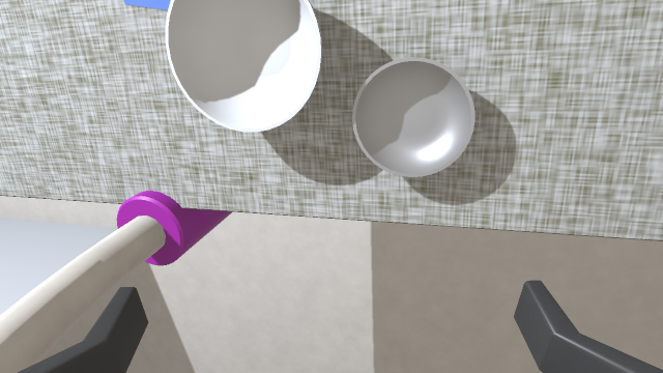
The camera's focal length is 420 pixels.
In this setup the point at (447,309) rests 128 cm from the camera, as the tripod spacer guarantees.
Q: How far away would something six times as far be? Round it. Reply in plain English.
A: It works out to 768 cm.
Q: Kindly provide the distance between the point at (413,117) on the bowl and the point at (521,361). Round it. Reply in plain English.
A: It comes to 118 cm.
